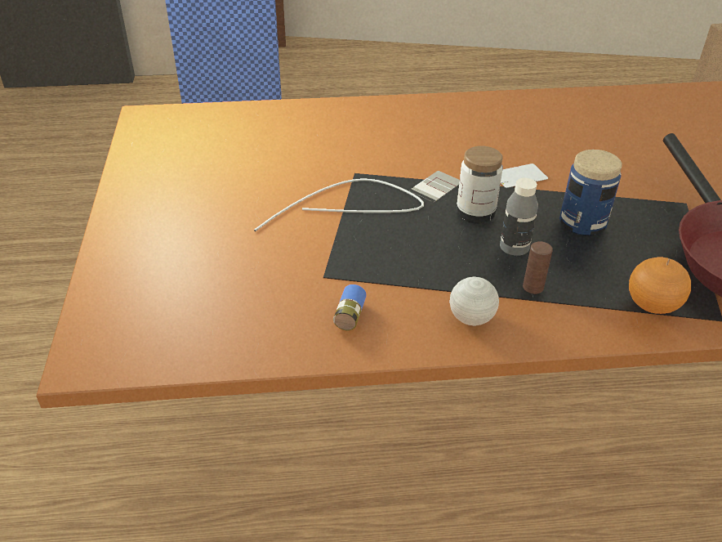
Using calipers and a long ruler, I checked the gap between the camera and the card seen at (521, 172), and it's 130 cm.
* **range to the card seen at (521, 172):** 130 cm
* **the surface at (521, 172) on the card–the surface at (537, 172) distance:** 2.9 cm
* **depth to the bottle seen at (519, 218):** 107.8 cm
